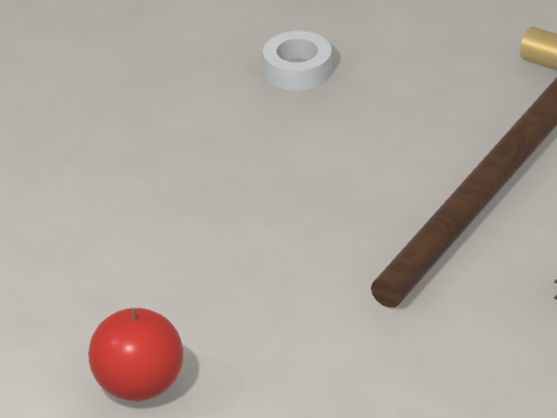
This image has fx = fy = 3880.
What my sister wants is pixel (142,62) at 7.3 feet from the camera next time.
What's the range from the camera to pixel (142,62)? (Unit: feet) Approximately 10 feet.
